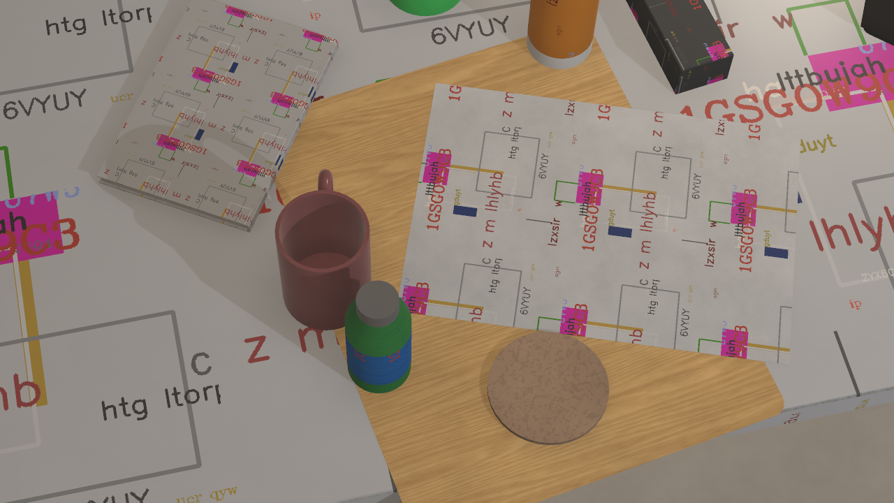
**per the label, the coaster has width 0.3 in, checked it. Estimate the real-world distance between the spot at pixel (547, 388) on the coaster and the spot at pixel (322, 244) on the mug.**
~0.7 ft

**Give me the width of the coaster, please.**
I think there's been a mix-up: it looks like 0.3 ft, not 0.3 in.

